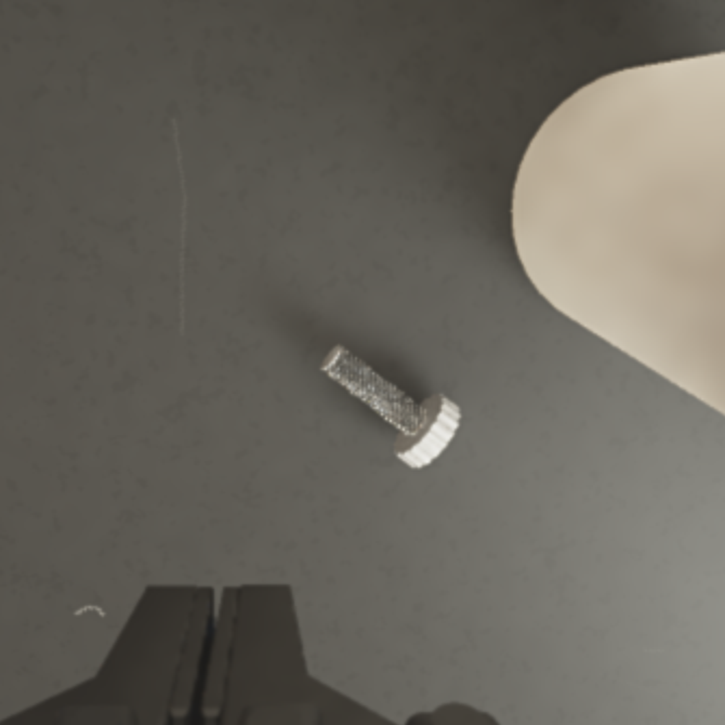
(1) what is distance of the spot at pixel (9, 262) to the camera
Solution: 148mm
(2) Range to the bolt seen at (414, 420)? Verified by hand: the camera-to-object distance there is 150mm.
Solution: 150mm
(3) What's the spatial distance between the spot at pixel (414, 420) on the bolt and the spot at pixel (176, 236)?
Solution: 54mm
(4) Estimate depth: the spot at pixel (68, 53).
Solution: 136mm
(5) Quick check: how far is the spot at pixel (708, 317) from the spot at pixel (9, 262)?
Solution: 115mm
